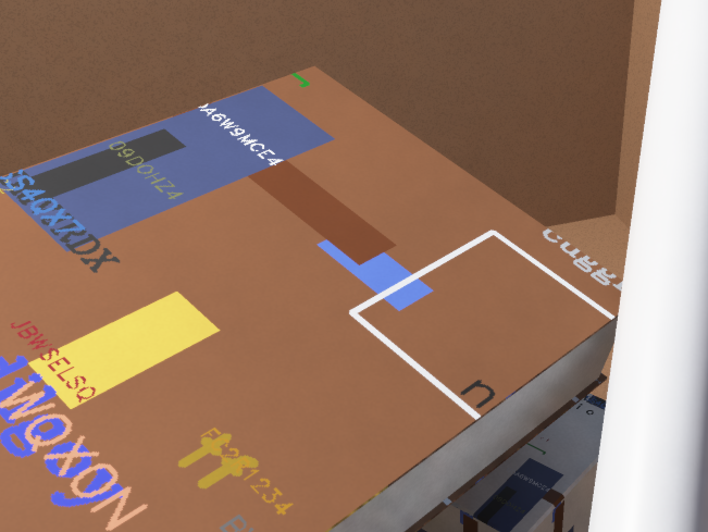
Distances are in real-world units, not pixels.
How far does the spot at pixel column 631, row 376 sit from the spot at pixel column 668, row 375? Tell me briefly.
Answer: That's roughly 0.3 in.
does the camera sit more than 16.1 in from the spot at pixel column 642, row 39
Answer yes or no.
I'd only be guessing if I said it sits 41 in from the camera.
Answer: yes
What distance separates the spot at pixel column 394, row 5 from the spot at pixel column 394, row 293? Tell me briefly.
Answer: It comes to 10.4 in.
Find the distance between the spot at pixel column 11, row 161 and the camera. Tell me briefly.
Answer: That's 18.6 in.
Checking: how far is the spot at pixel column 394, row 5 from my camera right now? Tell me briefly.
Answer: Around 18.8 in.
